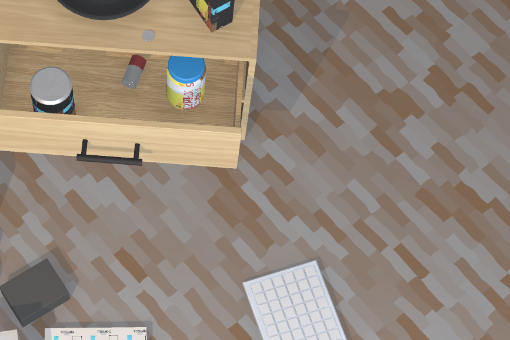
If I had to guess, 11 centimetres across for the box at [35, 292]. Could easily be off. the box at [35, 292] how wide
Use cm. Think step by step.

Depth: about 227.2 cm
Endpoints: (10, 307), (59, 278)
Apparent span = sqrt((59 - 10)^2 + (307 - 278)^2) = 57 px
Focal length: about 1390 px
Real span = depth * apparent span / focal length = 227.2 * 57 / 1390 = 9.3 cm
